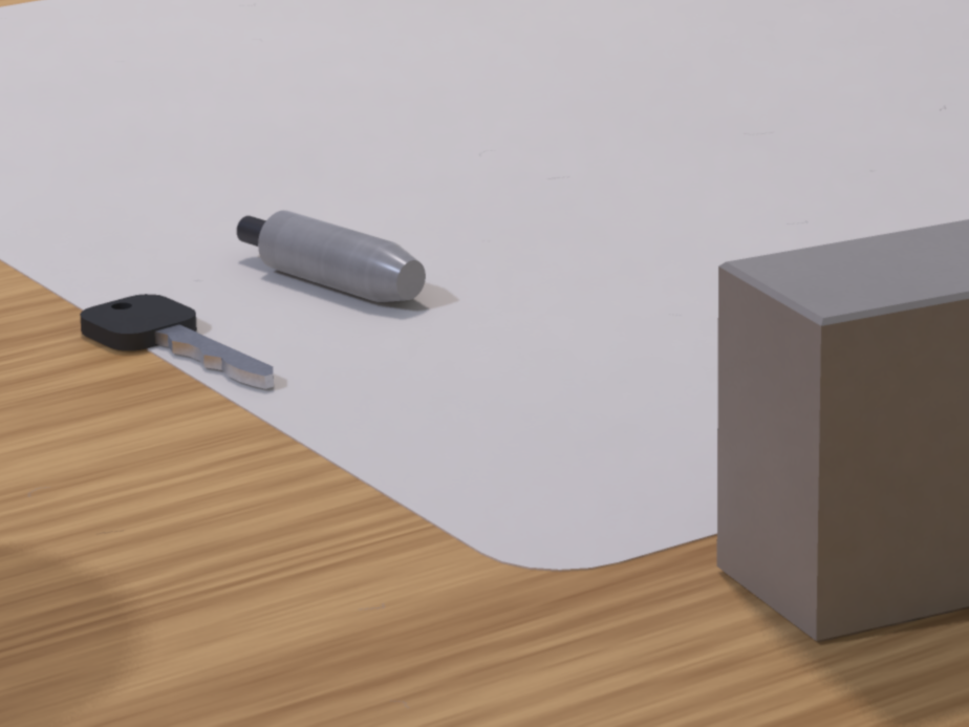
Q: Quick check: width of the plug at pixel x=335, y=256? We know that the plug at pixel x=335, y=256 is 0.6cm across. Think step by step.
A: Actual span: about 0.6 cm (given)
So the width is 0.6 cm.
